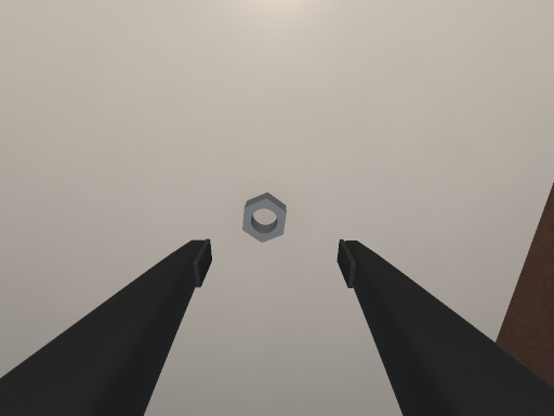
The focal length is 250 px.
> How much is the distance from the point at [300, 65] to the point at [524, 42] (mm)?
~178 millimetres
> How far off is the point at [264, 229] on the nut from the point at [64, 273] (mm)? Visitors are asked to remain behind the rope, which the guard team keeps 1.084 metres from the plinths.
~228 millimetres
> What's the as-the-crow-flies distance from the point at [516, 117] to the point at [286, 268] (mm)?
~250 millimetres
